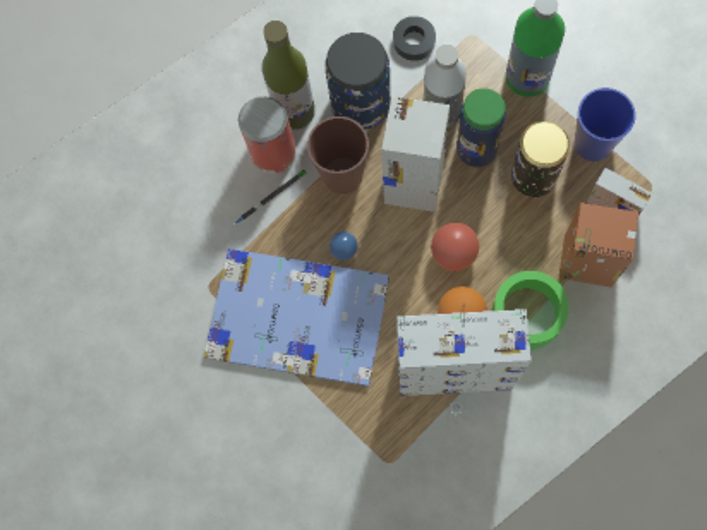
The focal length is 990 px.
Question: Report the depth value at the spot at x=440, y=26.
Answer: 1.49 m

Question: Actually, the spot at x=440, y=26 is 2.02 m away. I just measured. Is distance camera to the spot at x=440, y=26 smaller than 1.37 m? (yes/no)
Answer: no

